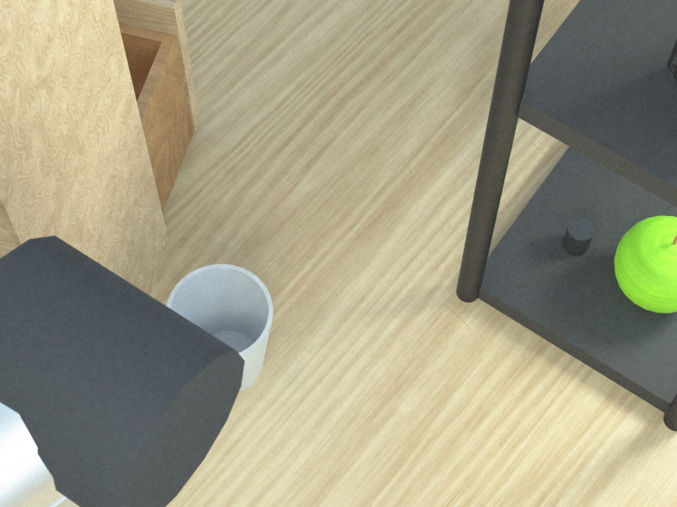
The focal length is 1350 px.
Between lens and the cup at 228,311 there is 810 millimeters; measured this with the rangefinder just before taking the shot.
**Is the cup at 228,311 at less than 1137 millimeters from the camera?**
yes

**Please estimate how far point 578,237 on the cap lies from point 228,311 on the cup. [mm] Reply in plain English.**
It comes to 218 millimeters.

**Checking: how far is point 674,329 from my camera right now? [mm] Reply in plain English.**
818 millimeters.

